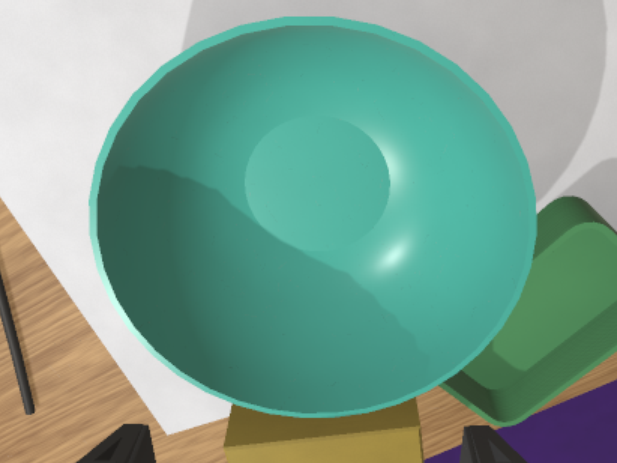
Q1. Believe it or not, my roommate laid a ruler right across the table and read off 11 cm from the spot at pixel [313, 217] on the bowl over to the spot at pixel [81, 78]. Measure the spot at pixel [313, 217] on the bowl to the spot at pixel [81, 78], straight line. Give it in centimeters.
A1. 11 cm

